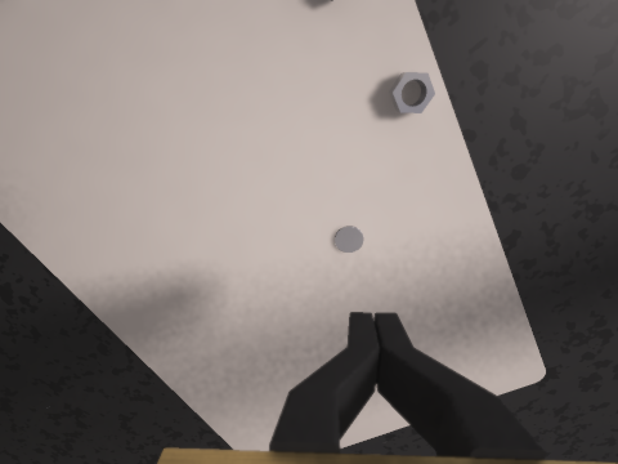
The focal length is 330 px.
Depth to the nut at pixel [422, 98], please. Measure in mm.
Its depth is about 171 millimetres.
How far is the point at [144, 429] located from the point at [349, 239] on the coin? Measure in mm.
Roughly 266 millimetres.
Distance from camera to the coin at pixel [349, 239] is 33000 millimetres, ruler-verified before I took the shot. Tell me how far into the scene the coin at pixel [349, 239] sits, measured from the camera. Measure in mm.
I think there's been a mix-up: it looks like 212 millimetres, not 33000 millimetres.
